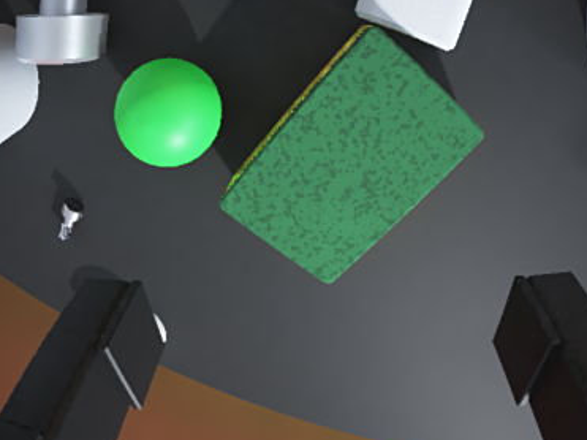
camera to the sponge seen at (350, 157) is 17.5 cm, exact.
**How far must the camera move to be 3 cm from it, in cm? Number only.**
14.5

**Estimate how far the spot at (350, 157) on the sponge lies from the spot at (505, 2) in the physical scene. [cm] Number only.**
11.8

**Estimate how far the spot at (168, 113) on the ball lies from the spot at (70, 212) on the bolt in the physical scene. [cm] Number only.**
12.2

